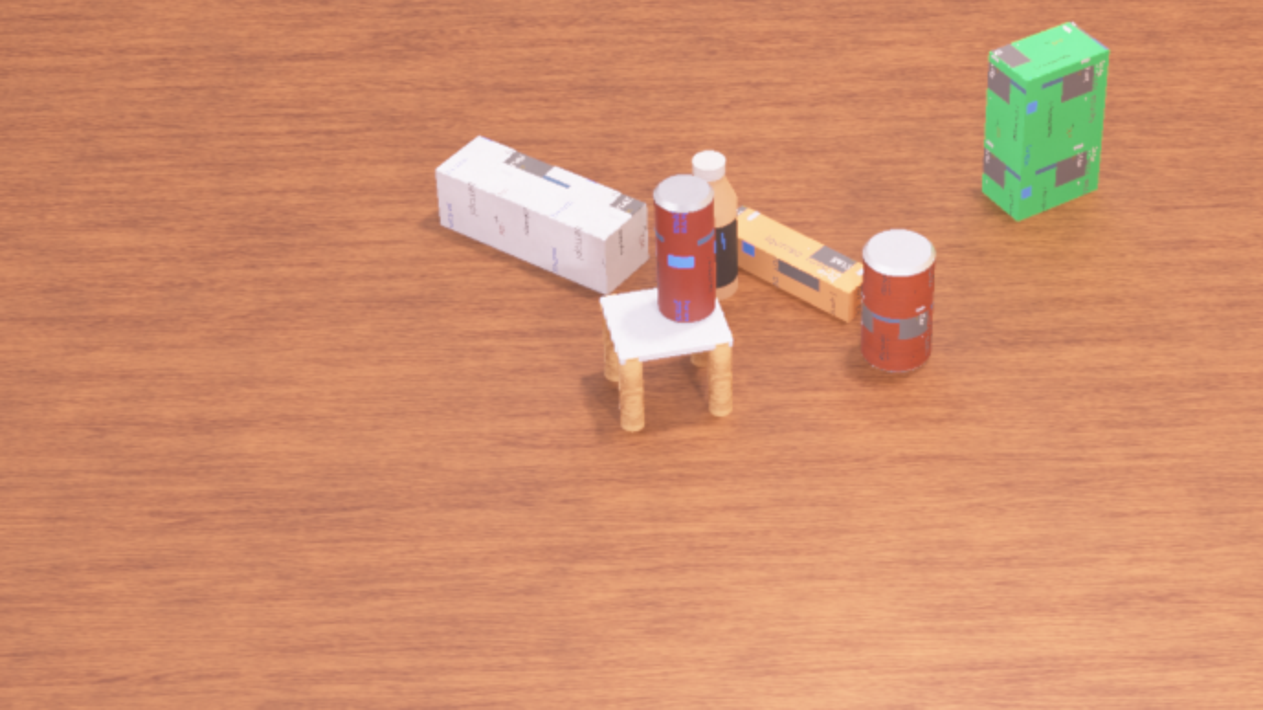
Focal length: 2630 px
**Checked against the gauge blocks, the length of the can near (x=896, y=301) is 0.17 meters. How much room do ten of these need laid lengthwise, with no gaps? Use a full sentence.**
It works out to 1.7 meters.

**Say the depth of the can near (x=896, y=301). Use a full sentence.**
The range from the camera to the can near (x=896, y=301) is 3.04 meters.

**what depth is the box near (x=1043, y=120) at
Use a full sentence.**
Relative to the camera, the box near (x=1043, y=120) sits at a depth of 3.27 meters.

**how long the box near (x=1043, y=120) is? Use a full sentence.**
The overall length of the box near (x=1043, y=120) works out to 0.24 meters.

